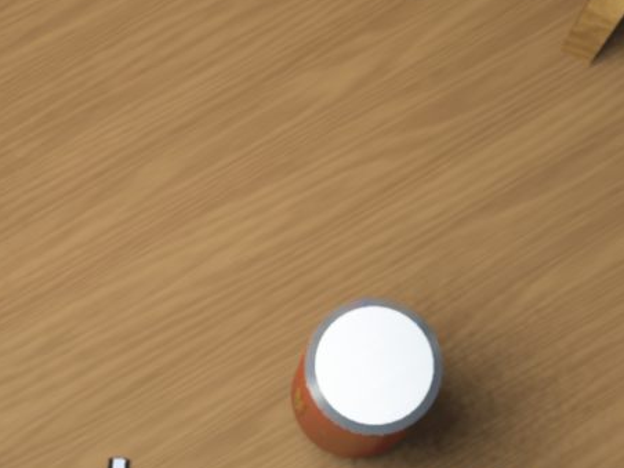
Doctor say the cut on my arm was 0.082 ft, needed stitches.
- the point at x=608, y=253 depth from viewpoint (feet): 4.8
